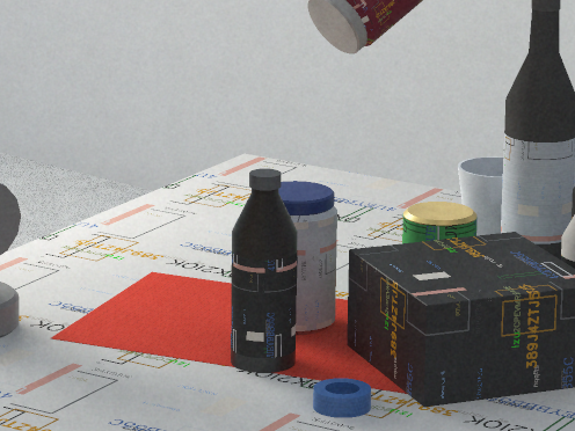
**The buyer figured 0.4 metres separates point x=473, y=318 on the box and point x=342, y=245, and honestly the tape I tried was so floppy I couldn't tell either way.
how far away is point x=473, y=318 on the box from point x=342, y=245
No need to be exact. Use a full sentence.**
A straight line from point x=473, y=318 on the box to point x=342, y=245 would be 0.5 metres long.

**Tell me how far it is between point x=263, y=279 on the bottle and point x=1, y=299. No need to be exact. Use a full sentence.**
A straight line from point x=263, y=279 on the bottle to point x=1, y=299 would be 0.3 metres long.

